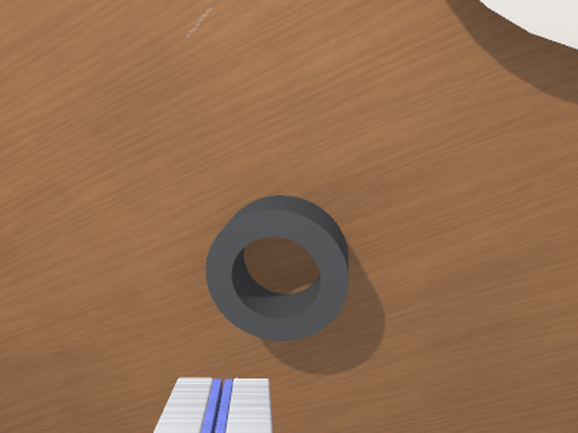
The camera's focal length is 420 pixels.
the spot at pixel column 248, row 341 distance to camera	7.1 inches
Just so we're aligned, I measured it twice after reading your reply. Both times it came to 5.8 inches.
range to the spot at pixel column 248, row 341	5.8 inches
